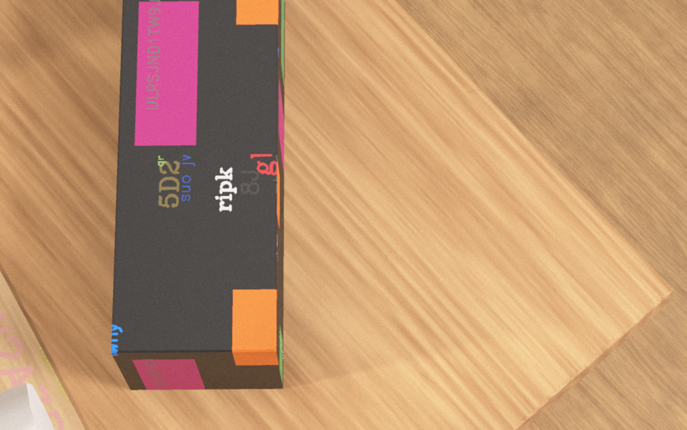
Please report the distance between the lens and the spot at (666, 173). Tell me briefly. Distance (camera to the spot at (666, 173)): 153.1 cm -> That's 153.1 cm.
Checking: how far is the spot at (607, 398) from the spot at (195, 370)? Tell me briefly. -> 82.5 cm
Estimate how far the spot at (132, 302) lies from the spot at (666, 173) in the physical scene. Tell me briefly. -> 92.1 cm
